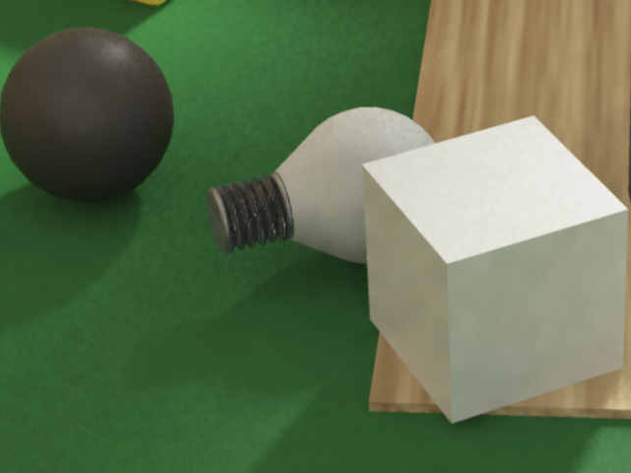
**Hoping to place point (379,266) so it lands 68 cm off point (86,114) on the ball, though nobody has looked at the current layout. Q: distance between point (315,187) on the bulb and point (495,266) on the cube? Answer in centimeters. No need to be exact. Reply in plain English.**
The Euclidean distance from point (315,187) on the bulb to point (495,266) on the cube measures 7 cm.

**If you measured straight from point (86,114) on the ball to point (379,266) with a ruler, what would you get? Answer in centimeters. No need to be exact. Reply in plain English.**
Measured in 3D, the distance from point (86,114) on the ball to point (379,266) is 9 cm.

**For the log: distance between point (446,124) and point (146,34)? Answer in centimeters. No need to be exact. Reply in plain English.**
Between point (446,124) and point (146,34), the distance is 10 cm.

